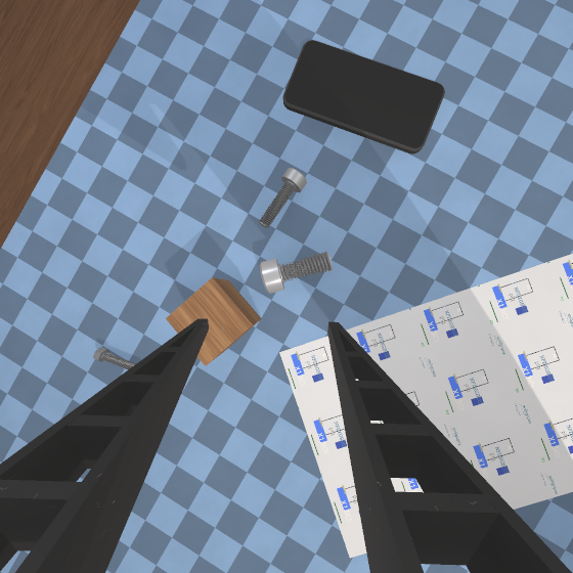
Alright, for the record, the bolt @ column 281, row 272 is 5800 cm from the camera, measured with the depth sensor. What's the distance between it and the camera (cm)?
About 24.5 cm, going by the photo. Is 5800 cm a typo?
